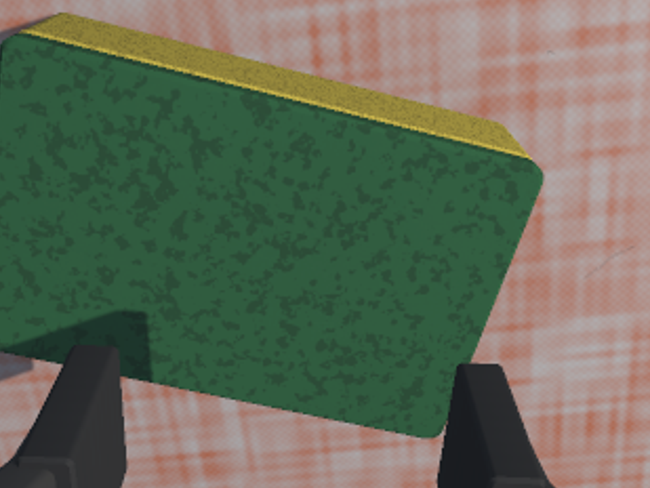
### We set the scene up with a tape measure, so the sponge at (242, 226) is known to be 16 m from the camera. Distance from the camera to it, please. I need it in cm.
I think there's been a mix-up: it looks like 15.8 centimetres, not 16 m.

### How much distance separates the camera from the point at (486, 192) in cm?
Approx. 15.6 centimetres.

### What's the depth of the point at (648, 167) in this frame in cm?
Approx. 19.1 centimetres.

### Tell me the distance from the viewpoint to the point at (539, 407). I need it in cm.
Approx. 22.1 centimetres.

